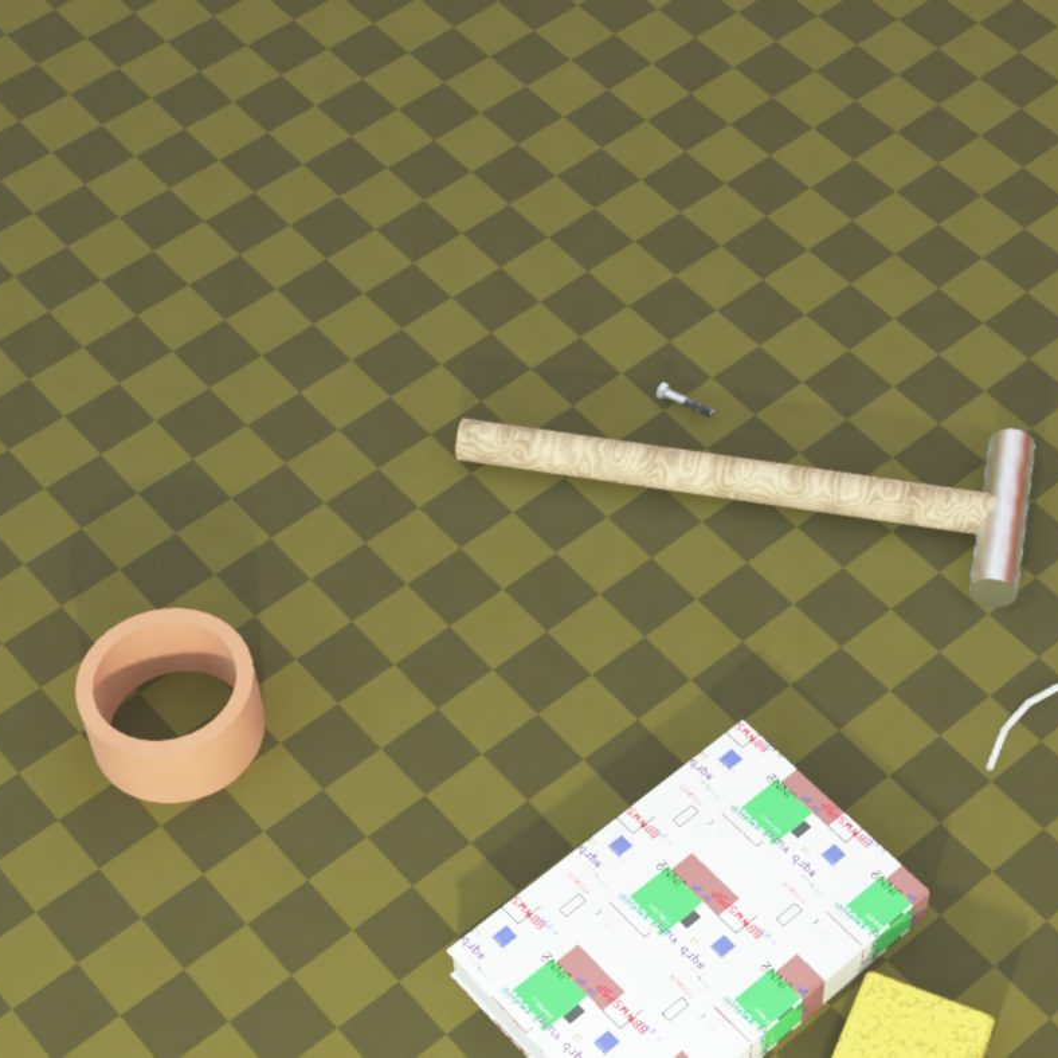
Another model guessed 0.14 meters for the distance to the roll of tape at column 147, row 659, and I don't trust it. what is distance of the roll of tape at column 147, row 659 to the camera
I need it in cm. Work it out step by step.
Real size ≈ 9.1 cm
Endpoints: (88, 733), (256, 677)
Apparent size = √((256 − 88)² + (733 − 677)²) = 177 px
Focal length ≈ 2480 px
Distance from the camera = focal length × real size ÷ apparent size = 2480 × 9.1 ÷ 177 = 127.5 cm
